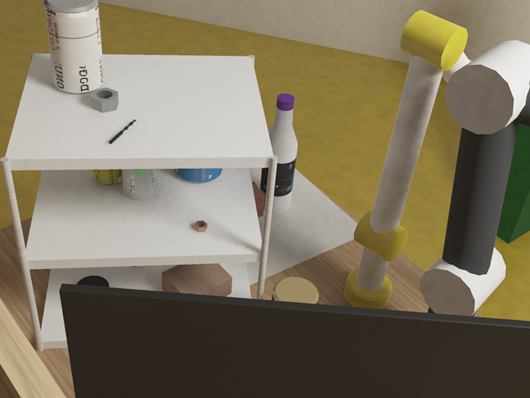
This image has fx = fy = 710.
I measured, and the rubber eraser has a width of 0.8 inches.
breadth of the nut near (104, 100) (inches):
1.4
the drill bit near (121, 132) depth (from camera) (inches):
34.7
